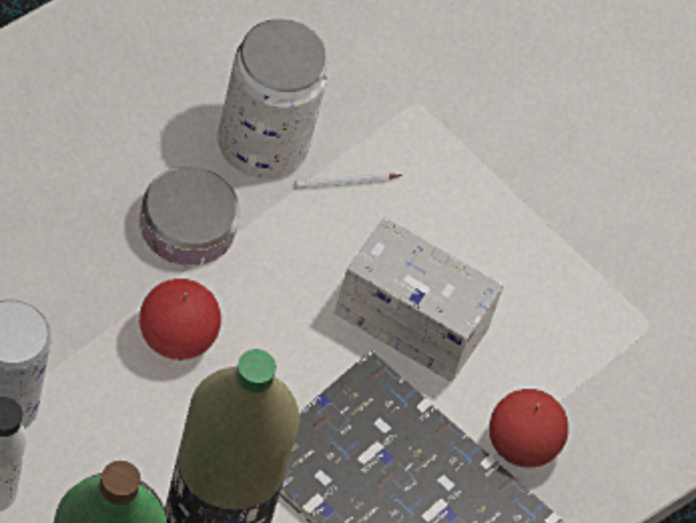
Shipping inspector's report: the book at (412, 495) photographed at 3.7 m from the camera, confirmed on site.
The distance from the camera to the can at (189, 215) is 3.79 m.
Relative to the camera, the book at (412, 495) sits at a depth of 3.7 m.
